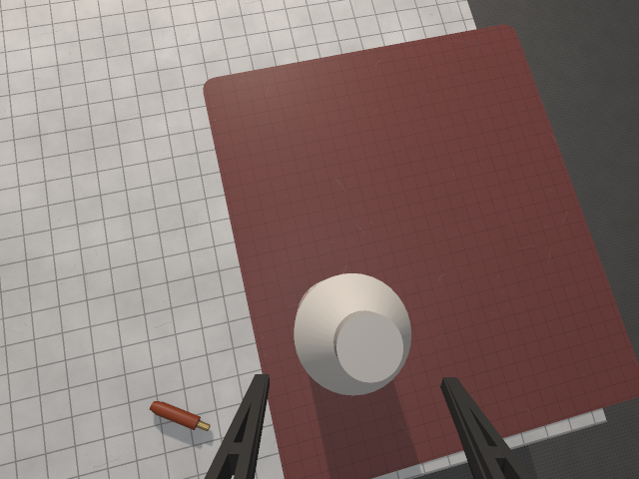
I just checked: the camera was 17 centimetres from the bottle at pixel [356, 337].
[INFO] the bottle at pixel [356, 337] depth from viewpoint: 17 centimetres
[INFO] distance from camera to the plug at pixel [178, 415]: 32.1 centimetres
